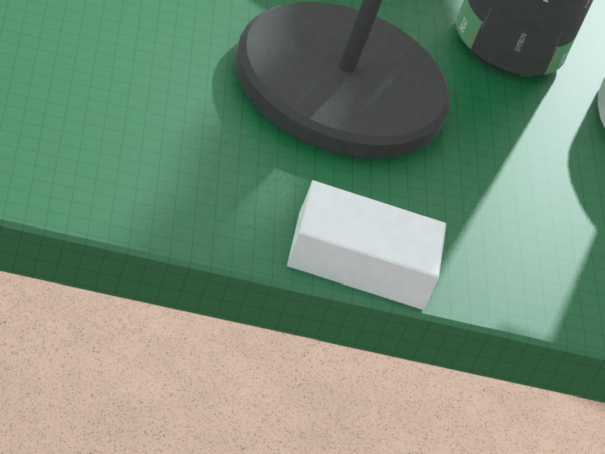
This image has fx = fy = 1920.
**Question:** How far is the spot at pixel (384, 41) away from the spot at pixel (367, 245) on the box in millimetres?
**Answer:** 167 mm

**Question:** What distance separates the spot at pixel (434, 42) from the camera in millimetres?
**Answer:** 1011 mm

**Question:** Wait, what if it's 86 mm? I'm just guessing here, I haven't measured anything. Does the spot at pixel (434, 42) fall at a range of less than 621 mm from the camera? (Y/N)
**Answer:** N

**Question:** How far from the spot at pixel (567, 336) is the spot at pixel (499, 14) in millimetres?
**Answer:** 196 mm

